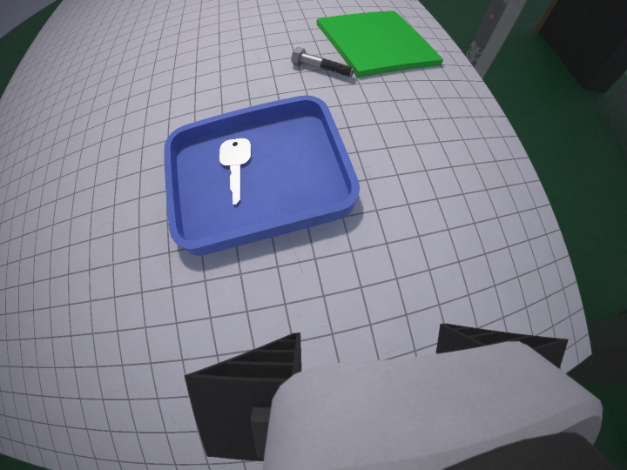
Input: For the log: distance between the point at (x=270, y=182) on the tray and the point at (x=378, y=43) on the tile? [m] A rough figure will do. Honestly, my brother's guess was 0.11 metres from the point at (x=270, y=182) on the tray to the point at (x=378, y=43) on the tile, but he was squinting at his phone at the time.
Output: 0.18
